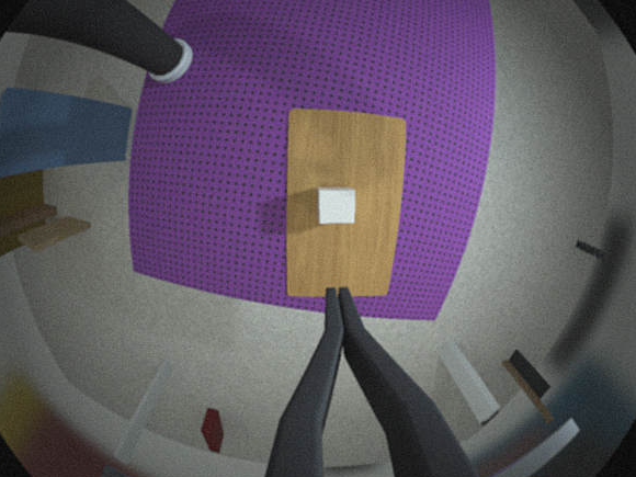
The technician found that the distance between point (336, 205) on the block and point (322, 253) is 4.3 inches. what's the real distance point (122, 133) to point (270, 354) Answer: 76.7 inches
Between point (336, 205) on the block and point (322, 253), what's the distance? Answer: 4.3 inches
